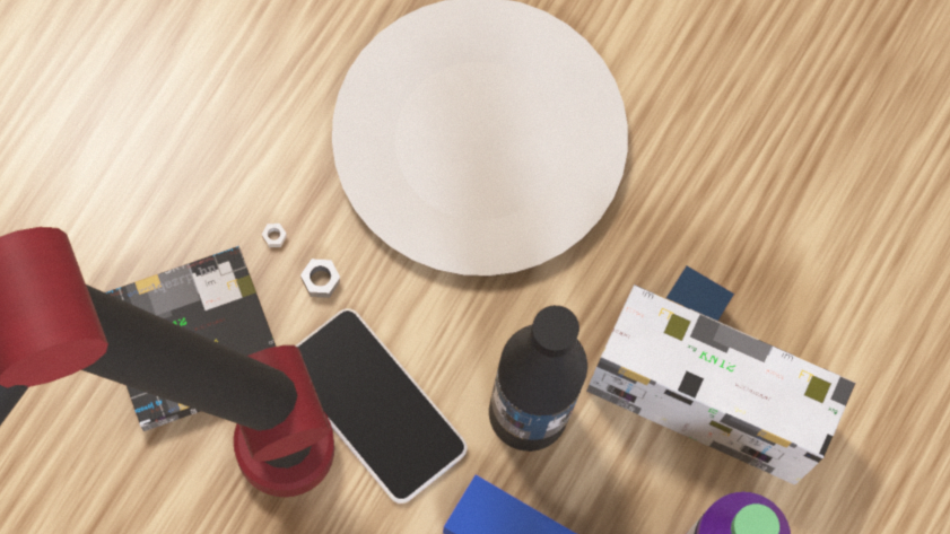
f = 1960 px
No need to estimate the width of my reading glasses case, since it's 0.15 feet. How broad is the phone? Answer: 0.2 feet
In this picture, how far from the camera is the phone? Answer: 4.8 feet
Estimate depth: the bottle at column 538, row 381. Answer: 4.3 feet
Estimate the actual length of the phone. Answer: 0.5 feet
